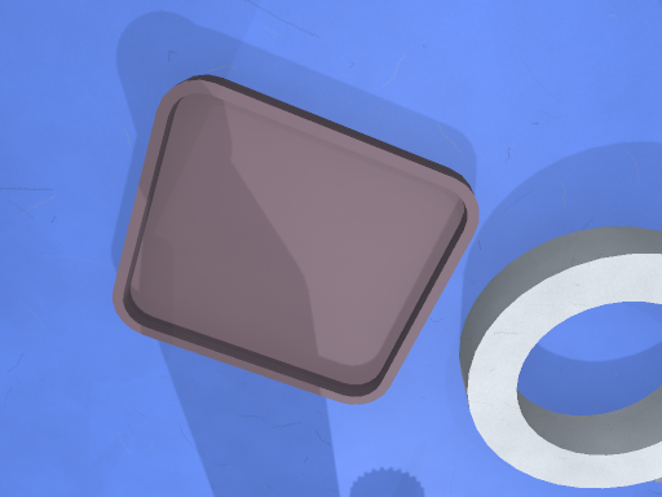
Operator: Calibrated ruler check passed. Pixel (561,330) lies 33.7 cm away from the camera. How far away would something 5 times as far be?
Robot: 168.5 cm.
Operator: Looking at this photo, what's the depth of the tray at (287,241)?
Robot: Around 31.8 cm.
